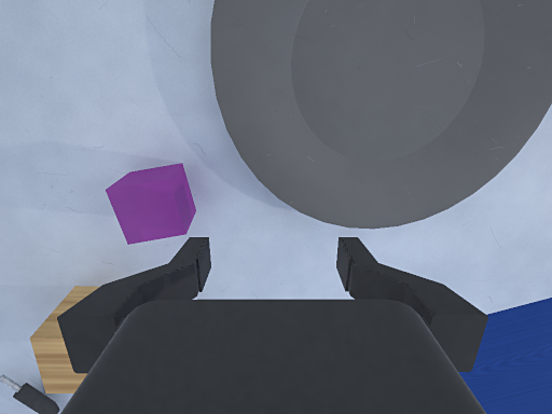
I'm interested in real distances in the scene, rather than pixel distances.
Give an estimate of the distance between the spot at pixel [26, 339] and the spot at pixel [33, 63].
roughly 19.2 centimeters
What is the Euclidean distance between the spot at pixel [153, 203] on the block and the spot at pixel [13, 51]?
roughly 10.2 centimeters
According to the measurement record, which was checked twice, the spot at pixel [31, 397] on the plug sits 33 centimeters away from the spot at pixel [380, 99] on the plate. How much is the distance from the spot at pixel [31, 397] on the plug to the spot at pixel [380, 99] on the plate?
33 centimeters
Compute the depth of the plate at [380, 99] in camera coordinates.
roughly 16.4 centimeters
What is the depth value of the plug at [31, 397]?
roughly 22.6 centimeters
